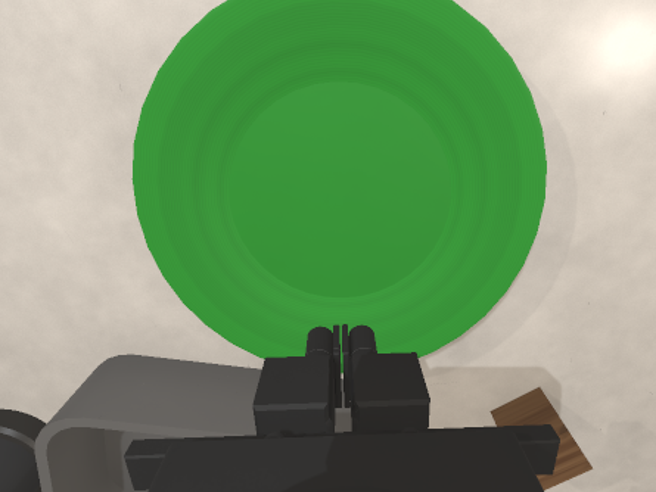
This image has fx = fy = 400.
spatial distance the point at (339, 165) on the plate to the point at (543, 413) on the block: 0.247 meters
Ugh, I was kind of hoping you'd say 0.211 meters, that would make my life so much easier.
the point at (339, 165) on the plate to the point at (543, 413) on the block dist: 0.247 meters
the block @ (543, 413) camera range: 0.306 meters
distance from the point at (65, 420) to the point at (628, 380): 0.421 meters
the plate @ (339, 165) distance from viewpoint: 0.262 meters
